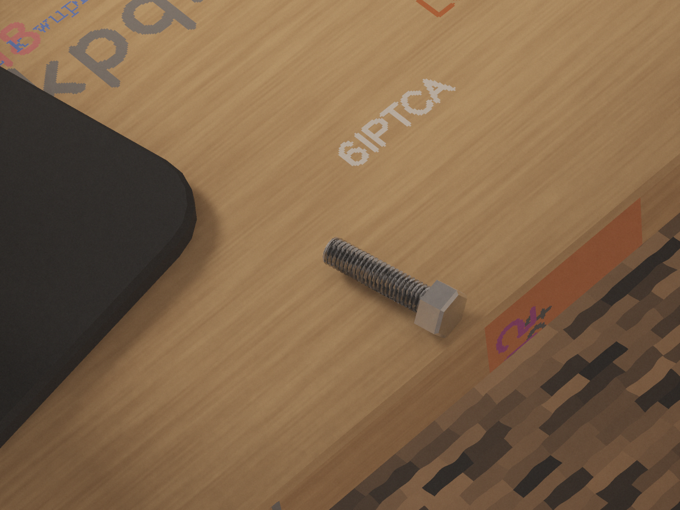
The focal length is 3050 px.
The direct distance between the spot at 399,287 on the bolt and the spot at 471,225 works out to 4cm.
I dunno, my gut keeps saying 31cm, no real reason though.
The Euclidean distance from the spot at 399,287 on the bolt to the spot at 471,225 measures 4cm.
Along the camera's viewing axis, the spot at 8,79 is 104cm out.
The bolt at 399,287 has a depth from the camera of 97cm.
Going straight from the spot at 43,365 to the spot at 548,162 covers 18cm.
